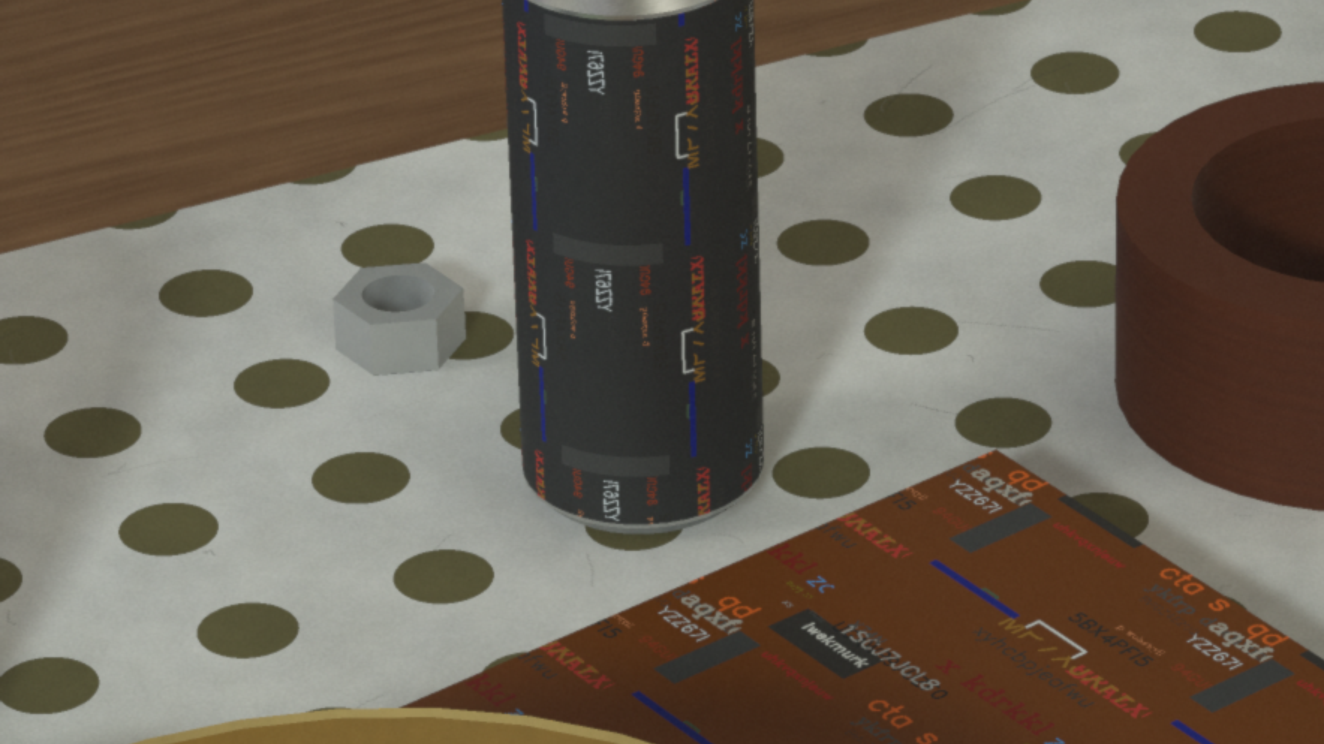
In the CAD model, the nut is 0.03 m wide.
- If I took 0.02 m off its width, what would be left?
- 0.01 m.
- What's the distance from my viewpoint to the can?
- 1.51 m.
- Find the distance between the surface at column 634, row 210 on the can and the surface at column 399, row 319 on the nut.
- 0.12 m.
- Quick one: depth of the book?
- 1.47 m.
